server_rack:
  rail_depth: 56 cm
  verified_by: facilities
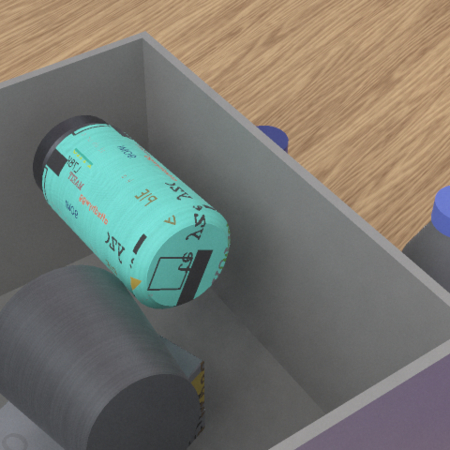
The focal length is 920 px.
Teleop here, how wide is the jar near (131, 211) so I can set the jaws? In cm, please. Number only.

6

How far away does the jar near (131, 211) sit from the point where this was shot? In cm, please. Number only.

48

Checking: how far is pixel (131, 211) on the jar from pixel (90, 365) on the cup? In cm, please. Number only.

9.6

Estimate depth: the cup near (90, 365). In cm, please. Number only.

41.6

